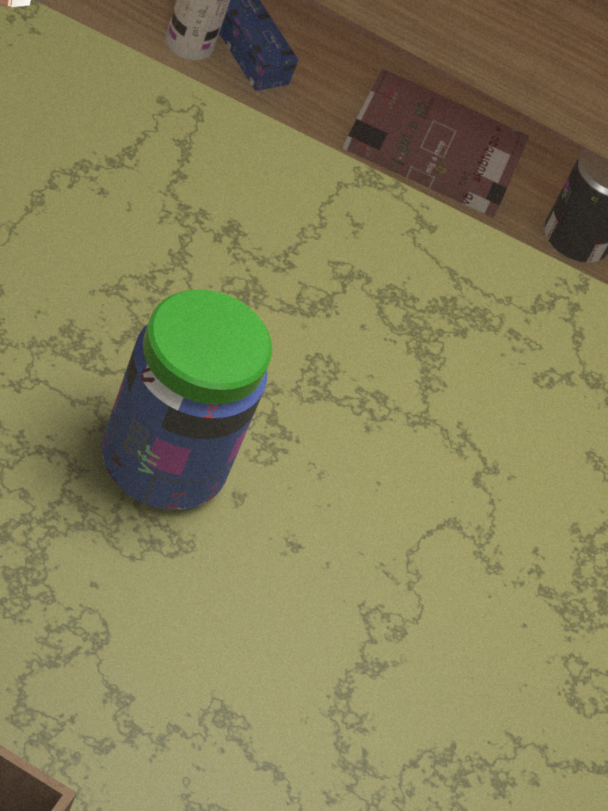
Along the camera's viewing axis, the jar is 114.3 cm out.
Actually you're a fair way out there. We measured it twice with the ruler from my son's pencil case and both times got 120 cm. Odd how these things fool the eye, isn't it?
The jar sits 120 cm from the camera.
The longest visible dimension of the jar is 11.5 cm.
